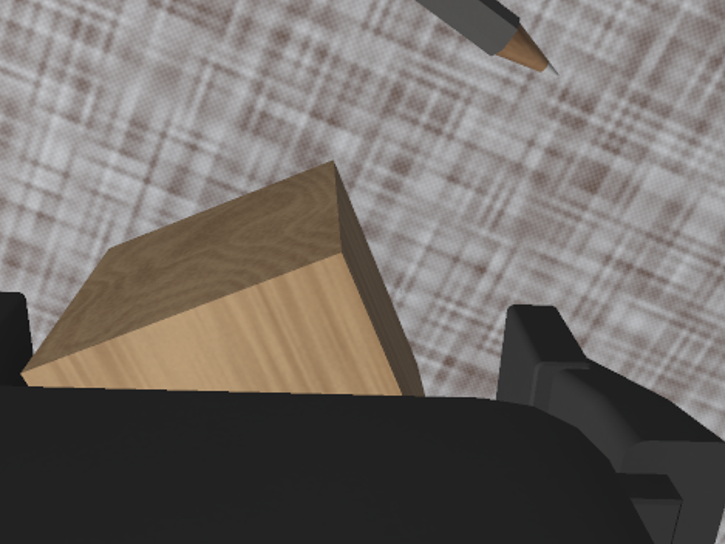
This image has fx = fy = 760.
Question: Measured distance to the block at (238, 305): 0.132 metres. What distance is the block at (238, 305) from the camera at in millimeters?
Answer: 132 mm

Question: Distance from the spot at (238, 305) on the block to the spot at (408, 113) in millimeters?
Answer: 75 mm

